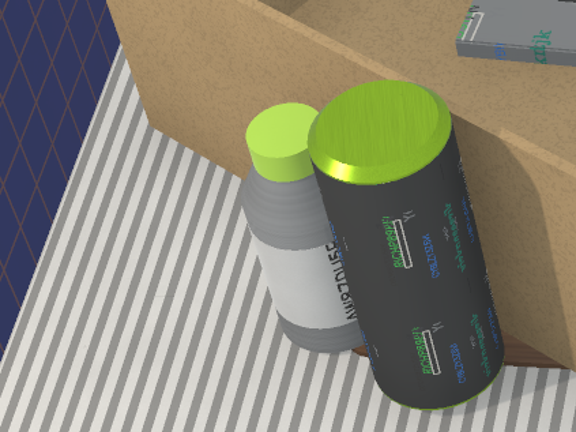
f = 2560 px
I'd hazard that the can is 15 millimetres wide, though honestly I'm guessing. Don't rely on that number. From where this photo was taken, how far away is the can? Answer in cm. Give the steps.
Physical size ≈ 5.2 cm
Edge pixels: (340, 262), (475, 228)
Apparent size = sqrt((475 - 340)^2 + (262 - 228)^2) = 139 px
Distance = focal length * physical size / apparent size = 2560 * 5.2 / 139 = 95.8 cm
